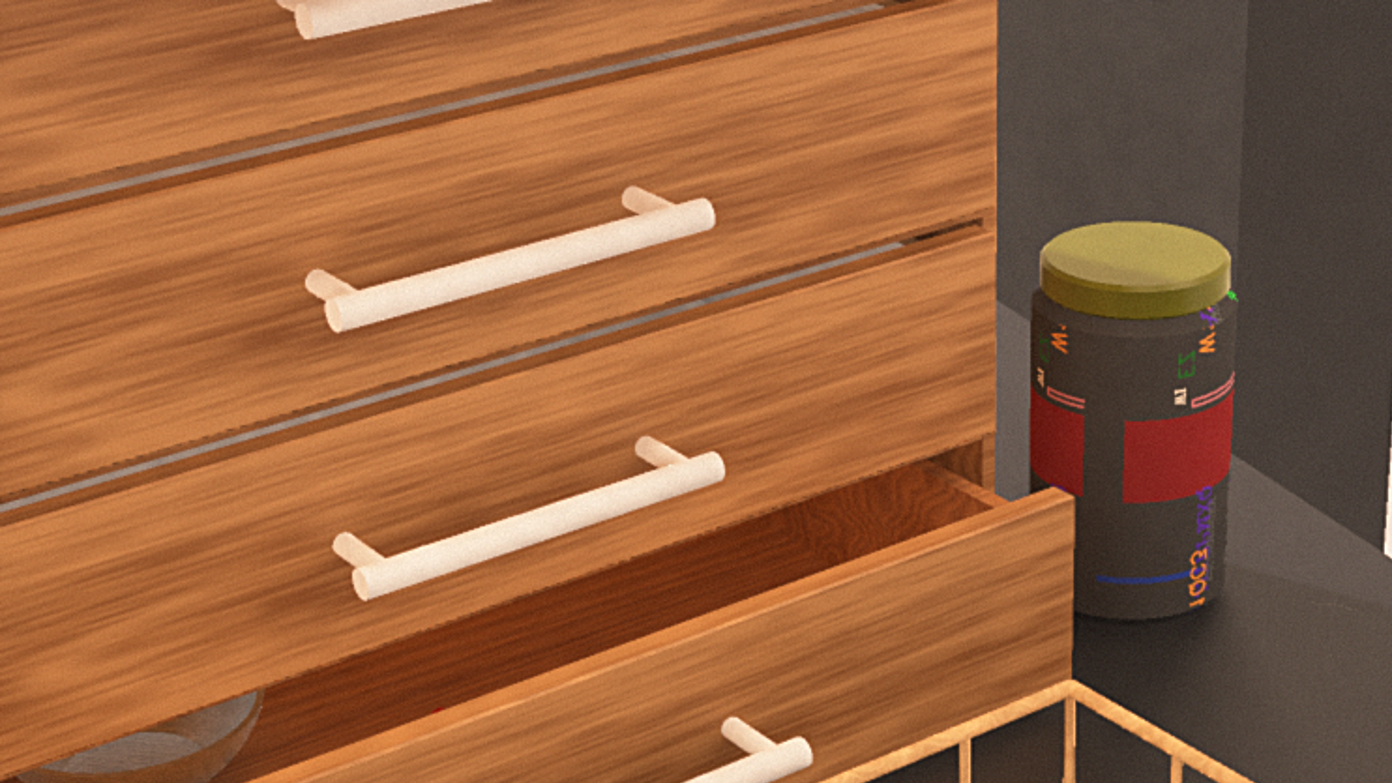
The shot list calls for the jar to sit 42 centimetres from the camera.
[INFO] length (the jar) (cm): 16.7
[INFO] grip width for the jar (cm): 8.1
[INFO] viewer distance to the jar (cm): 113.2
